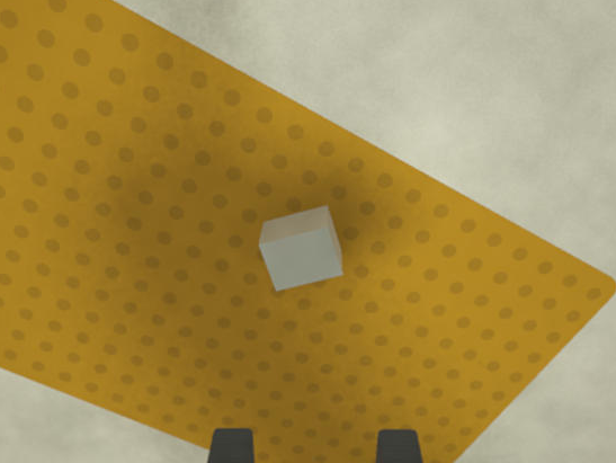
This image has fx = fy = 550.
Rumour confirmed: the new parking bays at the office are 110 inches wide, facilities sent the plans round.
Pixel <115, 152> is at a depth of 9.7 inches.
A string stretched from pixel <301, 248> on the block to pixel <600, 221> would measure 5.5 inches.
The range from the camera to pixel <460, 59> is 8.9 inches.
